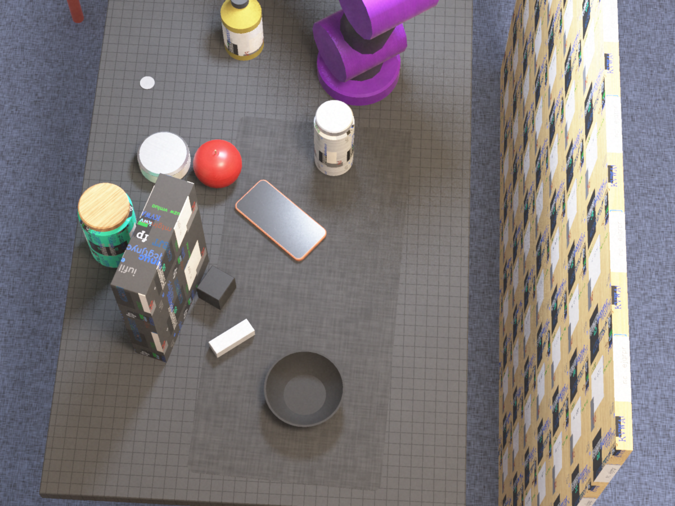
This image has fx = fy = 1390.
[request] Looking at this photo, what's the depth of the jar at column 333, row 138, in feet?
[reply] 7.1
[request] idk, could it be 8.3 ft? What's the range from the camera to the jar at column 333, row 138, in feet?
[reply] 7.1
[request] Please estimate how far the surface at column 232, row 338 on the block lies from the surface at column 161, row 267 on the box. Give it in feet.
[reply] 0.8
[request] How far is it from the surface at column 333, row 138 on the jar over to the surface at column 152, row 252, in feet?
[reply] 1.3
